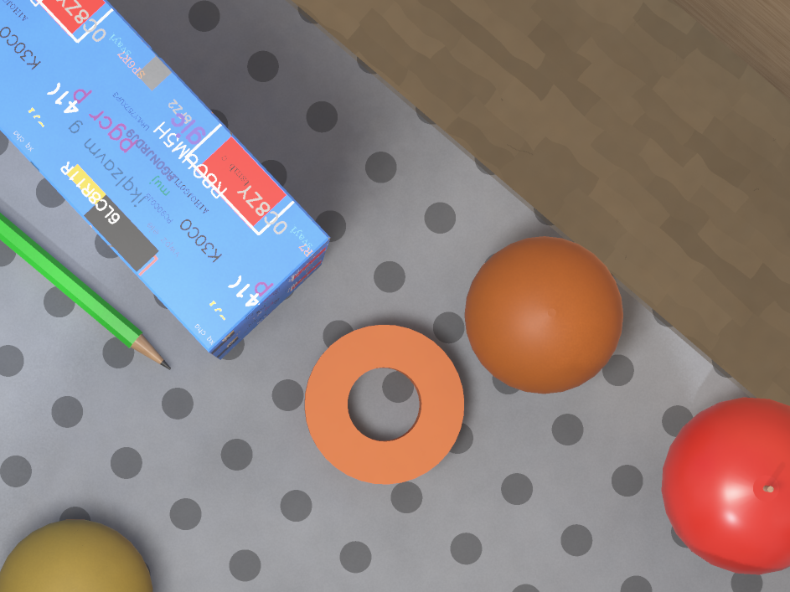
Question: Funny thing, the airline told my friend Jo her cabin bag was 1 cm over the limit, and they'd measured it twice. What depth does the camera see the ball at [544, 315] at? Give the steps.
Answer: Real size ~ 6.6 cm
Endpoints: (488, 260), (599, 371)
Size in the image = sqrt((599 - 488)**2 + (371 - 260)**2) = 157 px
Focal length ~ 2640 px
Depth = focal length * real size / size in the image = 2640 * 6.6 / 157 = 111.0 cm
